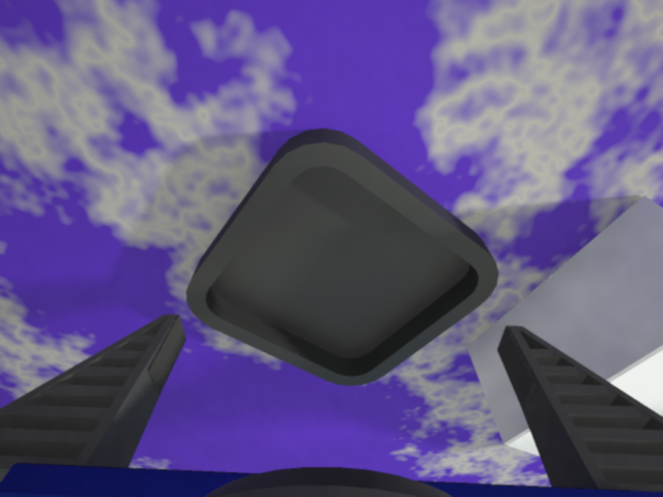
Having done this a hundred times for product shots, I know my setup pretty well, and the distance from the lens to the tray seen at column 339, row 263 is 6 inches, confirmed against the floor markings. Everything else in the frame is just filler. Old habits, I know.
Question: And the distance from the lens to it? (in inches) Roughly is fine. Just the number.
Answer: 6

